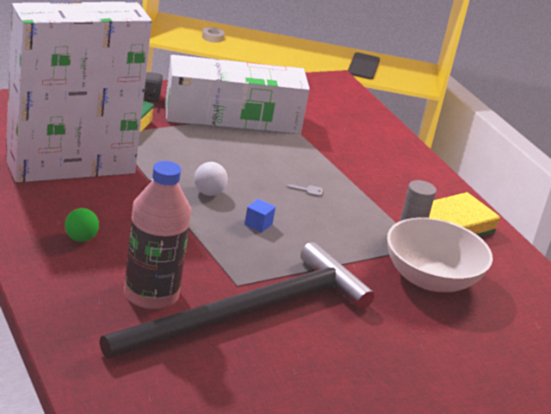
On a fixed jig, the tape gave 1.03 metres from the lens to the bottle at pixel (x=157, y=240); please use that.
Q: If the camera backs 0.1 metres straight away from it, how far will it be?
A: 1.13 metres
